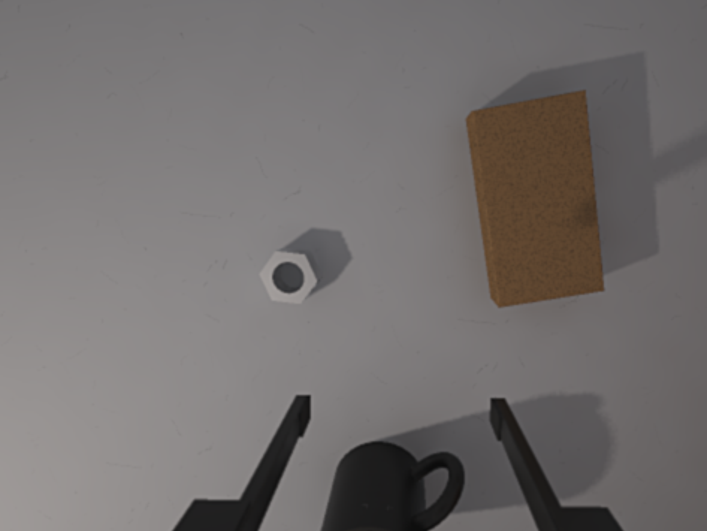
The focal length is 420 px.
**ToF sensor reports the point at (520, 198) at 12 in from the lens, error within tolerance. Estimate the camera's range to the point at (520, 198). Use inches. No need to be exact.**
12 in

